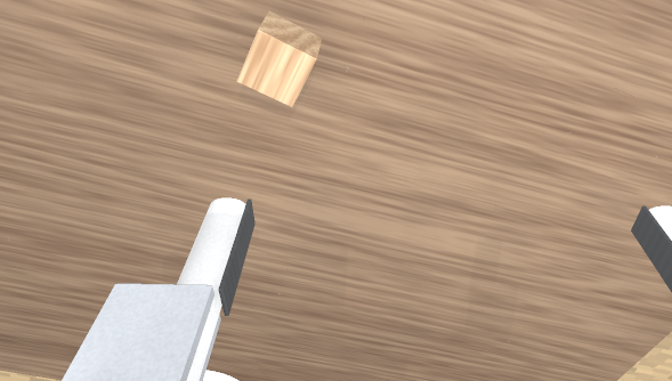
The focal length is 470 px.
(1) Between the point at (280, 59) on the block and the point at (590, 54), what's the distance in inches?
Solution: 6.4
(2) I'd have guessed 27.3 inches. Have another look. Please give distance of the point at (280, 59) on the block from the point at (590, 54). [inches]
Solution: 6.4
